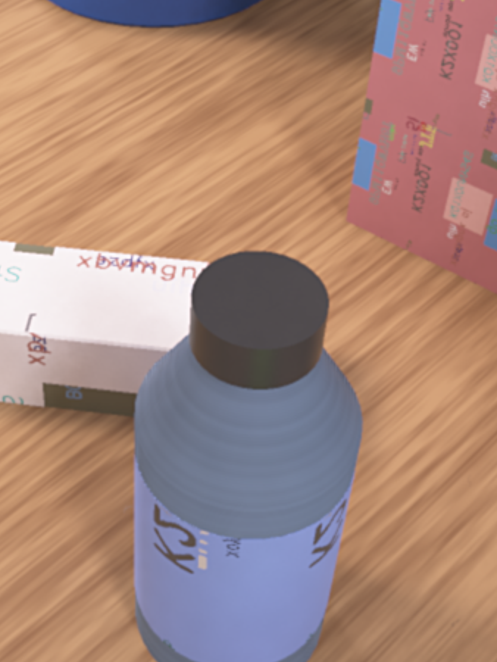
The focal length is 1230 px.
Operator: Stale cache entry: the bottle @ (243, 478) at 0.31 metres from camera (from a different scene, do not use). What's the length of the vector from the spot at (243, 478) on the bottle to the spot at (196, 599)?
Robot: Around 0.05 metres
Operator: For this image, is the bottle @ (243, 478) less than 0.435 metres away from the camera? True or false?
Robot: True
